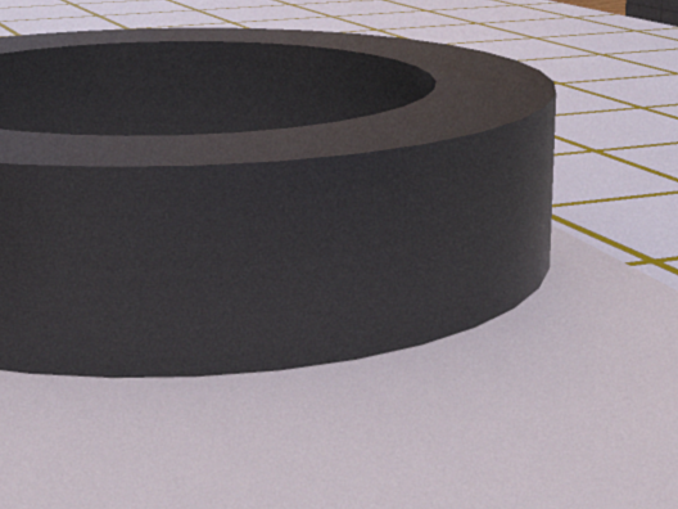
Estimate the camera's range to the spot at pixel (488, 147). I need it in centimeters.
18.7
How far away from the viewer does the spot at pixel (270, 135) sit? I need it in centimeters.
18.2
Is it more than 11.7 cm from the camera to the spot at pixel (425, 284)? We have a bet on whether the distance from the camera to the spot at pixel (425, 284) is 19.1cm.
Yes.
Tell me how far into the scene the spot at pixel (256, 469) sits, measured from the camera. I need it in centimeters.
15
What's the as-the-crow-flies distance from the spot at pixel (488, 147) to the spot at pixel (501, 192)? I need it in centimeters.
0.7
